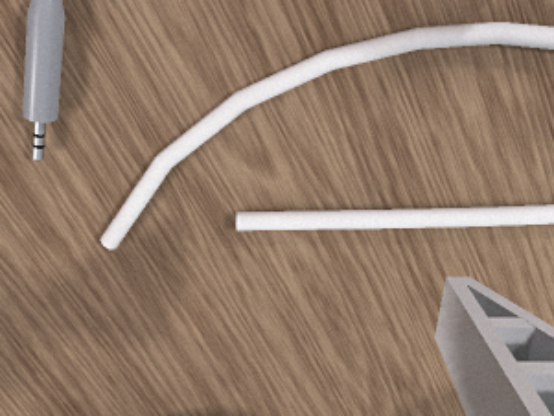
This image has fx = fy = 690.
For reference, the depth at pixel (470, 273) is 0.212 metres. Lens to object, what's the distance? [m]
0.212 metres
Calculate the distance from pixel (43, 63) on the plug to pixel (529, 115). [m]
0.127 metres
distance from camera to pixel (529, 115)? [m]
0.188 metres
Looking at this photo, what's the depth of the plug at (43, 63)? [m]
0.165 metres
